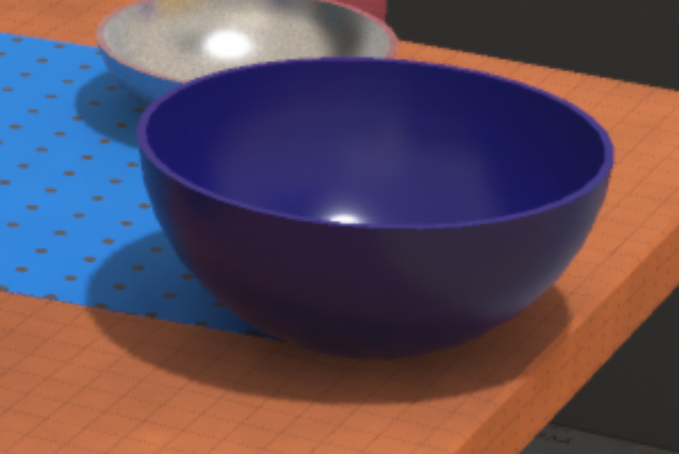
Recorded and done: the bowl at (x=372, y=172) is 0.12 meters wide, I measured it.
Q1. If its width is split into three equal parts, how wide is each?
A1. That comes to 0.04 meters.

